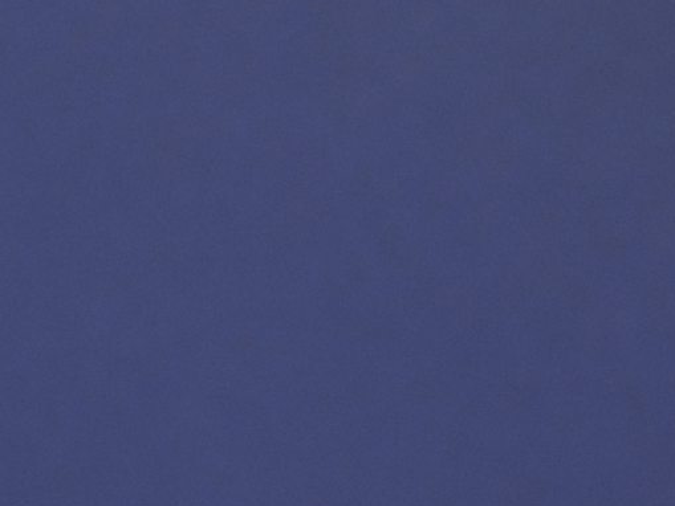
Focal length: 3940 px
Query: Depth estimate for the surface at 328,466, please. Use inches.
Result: 23 inches.
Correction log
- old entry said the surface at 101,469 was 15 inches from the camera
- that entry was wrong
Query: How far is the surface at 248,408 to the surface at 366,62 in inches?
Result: 2 inches.
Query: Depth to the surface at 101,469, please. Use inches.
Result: 24 inches.
